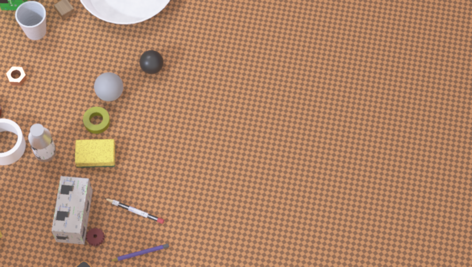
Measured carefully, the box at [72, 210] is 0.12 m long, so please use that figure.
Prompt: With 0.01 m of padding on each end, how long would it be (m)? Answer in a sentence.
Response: That would be 0.14 m.

